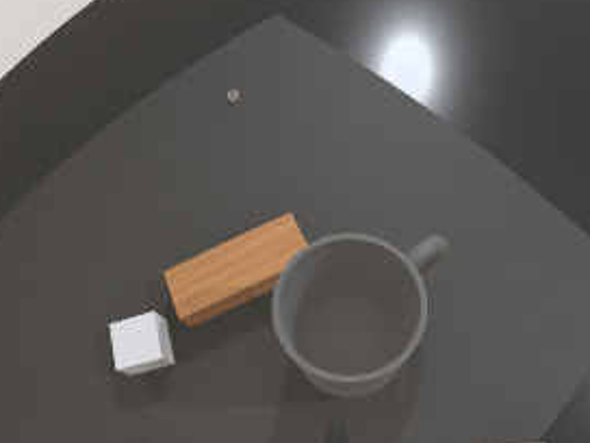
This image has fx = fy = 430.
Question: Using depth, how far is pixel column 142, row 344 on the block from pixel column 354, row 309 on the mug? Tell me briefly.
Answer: Estimated: 14.3 centimeters.

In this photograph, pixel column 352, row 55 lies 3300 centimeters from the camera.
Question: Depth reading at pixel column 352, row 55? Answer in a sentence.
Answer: 3300 centimeters can't be right. It looks like about 39.7 centimeters.

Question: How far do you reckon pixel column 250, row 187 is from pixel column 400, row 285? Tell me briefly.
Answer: Close to 15.7 centimeters.

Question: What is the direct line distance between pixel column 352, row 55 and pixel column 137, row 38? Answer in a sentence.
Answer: I'd say 25.6 centimeters.

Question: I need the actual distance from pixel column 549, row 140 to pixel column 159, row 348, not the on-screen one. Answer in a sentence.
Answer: That's roughly 35.4 centimeters.

